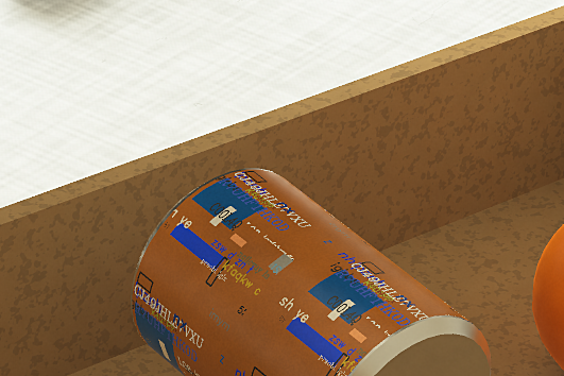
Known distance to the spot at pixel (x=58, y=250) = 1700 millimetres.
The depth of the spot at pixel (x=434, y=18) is 2088 millimetres.
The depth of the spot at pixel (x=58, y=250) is 1700 millimetres.
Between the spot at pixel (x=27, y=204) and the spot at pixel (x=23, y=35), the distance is 381 millimetres.
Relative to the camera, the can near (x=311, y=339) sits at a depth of 1573 millimetres.
